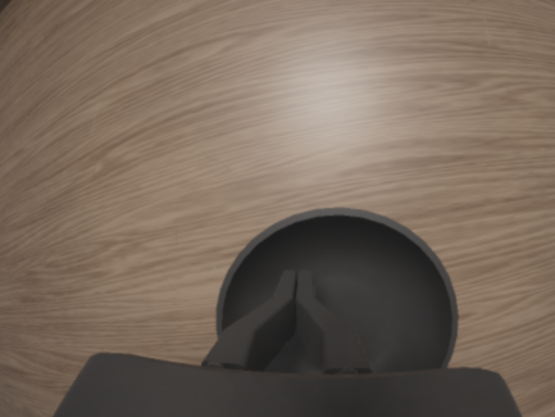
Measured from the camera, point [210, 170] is 154mm away.
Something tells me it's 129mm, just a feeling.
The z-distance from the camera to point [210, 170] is 154mm.
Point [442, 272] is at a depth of 101mm.
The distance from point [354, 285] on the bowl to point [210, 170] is 95mm.
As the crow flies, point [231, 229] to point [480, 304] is 138mm.
